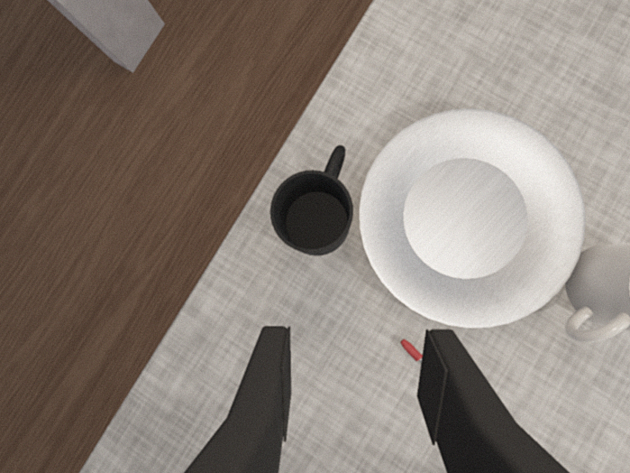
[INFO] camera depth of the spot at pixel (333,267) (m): 0.367
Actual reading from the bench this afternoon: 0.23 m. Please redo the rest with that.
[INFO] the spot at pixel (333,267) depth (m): 0.23
